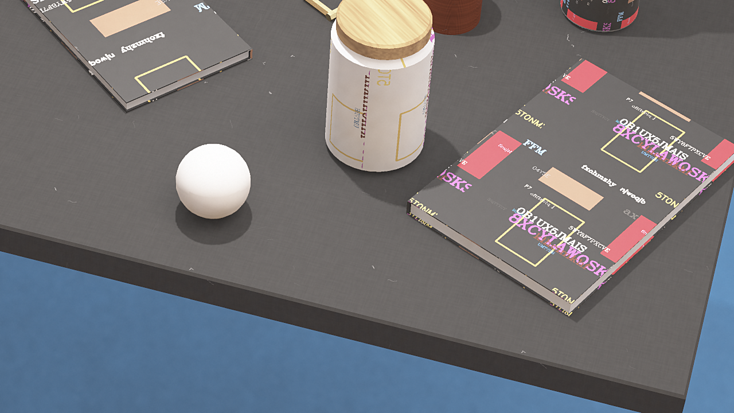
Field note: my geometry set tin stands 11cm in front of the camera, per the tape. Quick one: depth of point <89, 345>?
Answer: 265cm
